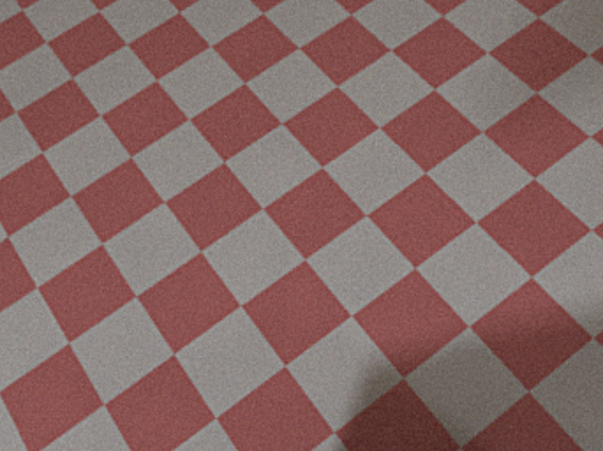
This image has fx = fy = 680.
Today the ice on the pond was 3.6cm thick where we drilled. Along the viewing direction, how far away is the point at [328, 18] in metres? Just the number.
0.463
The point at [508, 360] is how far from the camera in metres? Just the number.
0.329
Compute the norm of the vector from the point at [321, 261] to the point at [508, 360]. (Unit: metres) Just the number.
0.113
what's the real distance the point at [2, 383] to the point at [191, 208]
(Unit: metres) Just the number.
0.139
